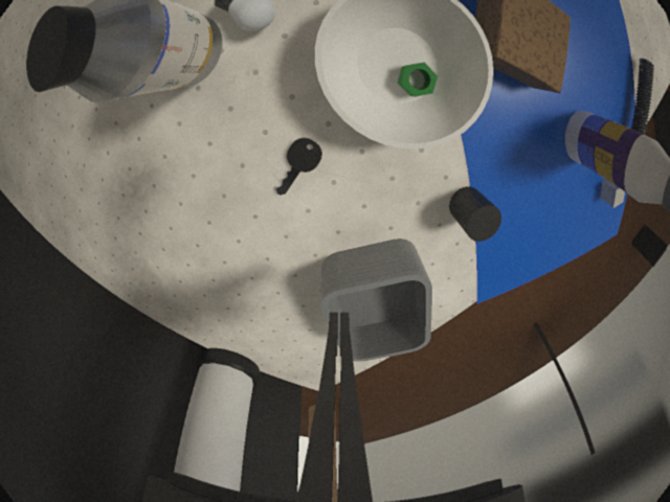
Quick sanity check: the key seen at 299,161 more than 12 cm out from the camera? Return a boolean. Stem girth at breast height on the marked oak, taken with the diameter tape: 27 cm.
True

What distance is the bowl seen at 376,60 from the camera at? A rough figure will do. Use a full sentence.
The scene depth at the bowl seen at 376,60 is 11 cm.

